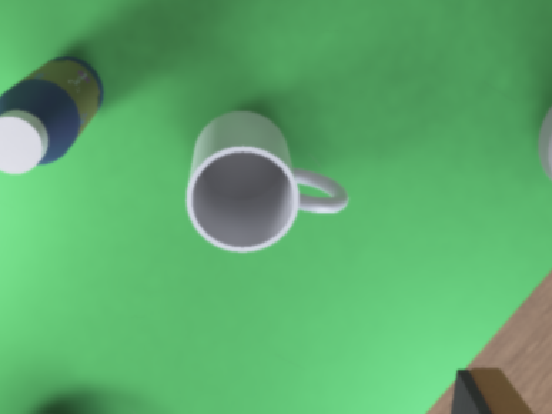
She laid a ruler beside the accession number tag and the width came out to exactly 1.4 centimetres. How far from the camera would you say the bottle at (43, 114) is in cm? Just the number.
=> 36.8
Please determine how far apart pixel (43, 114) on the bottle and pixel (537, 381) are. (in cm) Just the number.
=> 156.4
